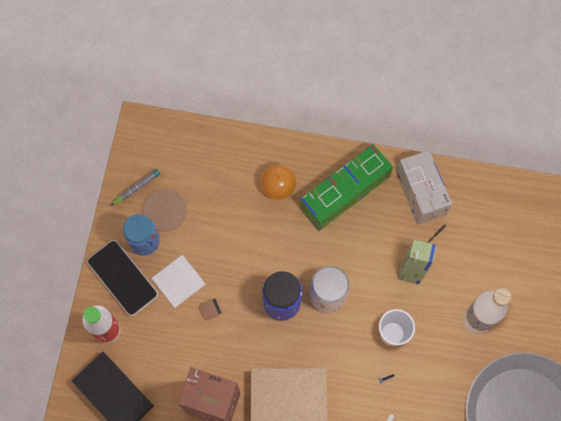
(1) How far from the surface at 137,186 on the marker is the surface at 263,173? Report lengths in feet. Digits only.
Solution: 0.9
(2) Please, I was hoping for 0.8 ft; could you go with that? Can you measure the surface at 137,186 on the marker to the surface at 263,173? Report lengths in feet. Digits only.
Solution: 0.9
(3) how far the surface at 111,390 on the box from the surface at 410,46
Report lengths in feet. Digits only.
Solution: 5.1
